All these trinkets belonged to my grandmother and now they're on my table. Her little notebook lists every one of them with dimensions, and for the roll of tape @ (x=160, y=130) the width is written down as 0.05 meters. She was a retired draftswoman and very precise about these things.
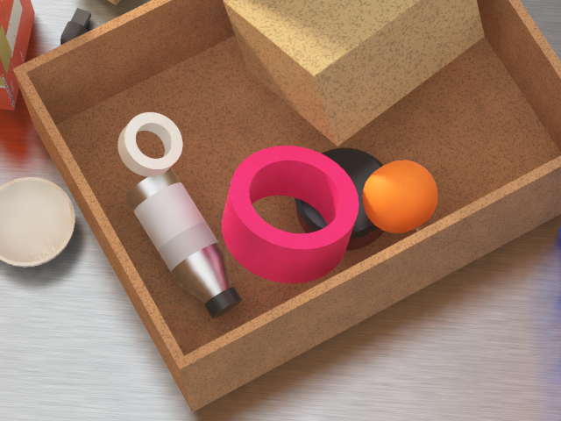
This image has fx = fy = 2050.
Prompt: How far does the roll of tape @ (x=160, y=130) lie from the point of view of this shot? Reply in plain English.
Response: Measured from the camera, the roll of tape @ (x=160, y=130) is 1.6 meters away.

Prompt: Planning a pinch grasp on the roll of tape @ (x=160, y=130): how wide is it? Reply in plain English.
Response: Edge to edge, the roll of tape @ (x=160, y=130) spans 0.05 meters.

